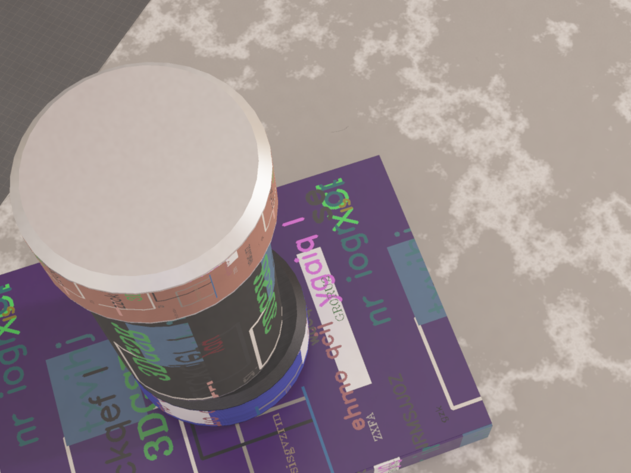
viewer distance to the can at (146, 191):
13.5 inches.
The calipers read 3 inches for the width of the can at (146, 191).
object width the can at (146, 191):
3 inches.
